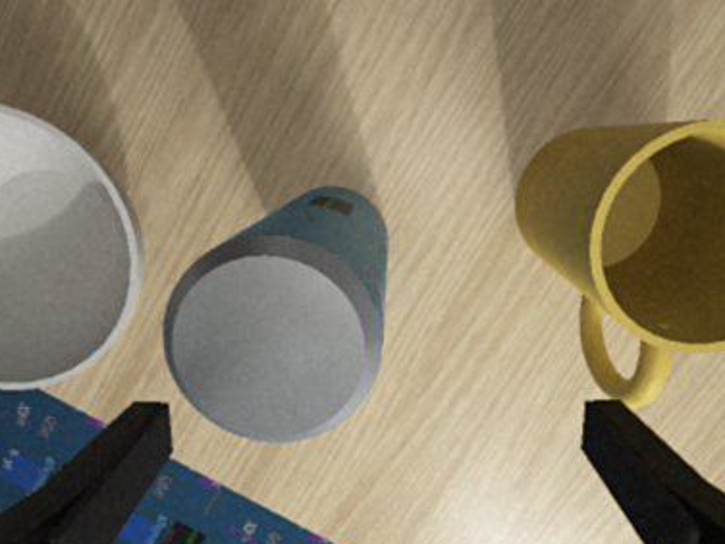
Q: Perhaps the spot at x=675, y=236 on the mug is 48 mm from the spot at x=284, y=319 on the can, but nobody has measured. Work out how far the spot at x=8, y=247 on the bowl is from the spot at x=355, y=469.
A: 206 mm
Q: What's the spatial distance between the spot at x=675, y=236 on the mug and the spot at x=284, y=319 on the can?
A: 184 mm
